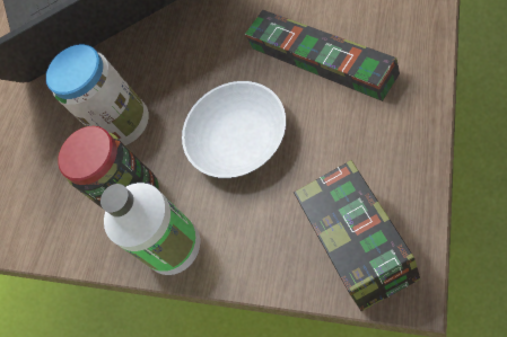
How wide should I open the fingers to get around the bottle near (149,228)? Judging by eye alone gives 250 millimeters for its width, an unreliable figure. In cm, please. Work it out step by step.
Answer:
Distance ~ 65.8 cm
Edges: (126, 250), (170, 202)
Span in pixels = sqrt((170 - 126)**2 + (250 - 202)**2) = 65 px
Focal length ~ 640 px
Real span = distance * span in pixels / focal length = 65.8 * 65 / 640 = 6.7 cm
